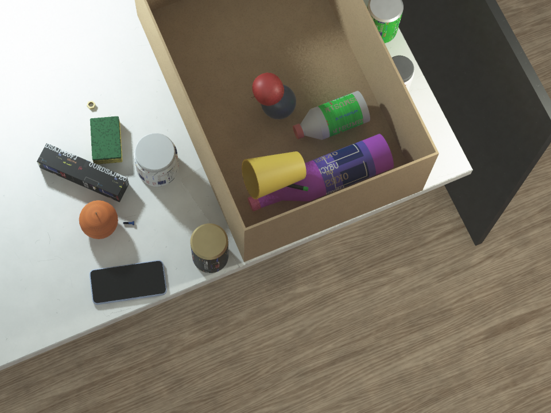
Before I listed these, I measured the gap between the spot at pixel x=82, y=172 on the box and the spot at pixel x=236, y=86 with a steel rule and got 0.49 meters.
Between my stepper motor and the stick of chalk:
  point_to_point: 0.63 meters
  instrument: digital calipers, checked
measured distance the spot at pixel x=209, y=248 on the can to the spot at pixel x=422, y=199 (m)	1.44
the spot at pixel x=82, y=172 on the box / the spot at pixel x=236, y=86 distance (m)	0.49
